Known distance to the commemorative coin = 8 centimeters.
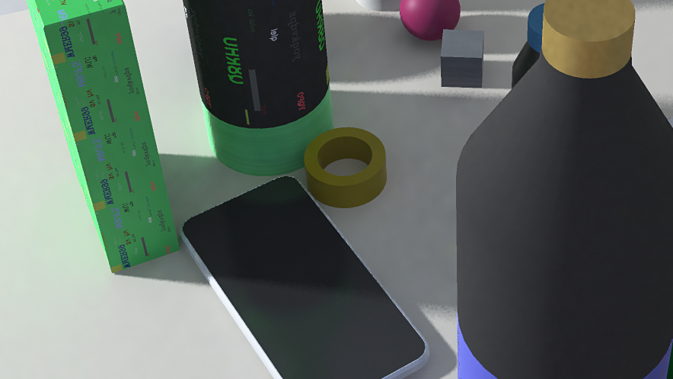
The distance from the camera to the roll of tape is 78.2 centimeters.
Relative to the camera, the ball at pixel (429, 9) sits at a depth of 87.5 centimeters.
